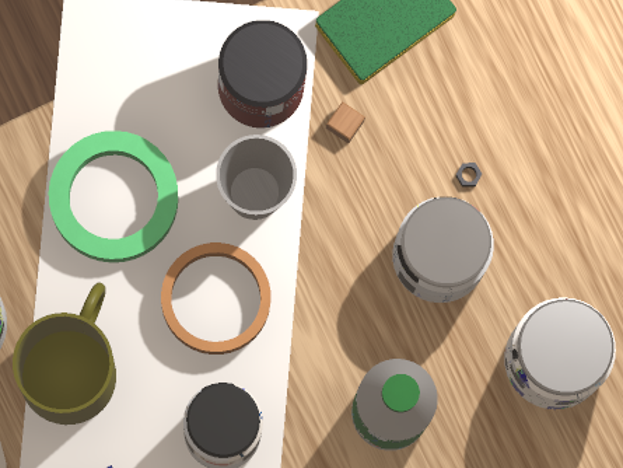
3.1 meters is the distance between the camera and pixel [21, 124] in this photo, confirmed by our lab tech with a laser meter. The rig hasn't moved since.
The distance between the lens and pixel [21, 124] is 3.1 meters.
